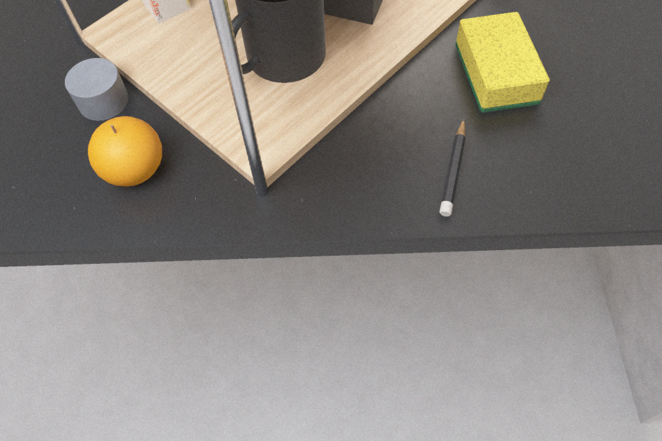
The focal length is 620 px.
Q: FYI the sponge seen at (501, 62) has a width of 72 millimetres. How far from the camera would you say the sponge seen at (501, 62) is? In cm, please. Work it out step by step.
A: Real span ~ 7.2 cm (your figure)
Endpoints: (466, 74), (534, 48)
Span in pixels = sqrt((534 - 466)**2 + (74 - 48)**2) = 73 px
Distance from the camera = focal length * real span / span in pixels = 620 * 7.2 / 73 = 61.2 cm
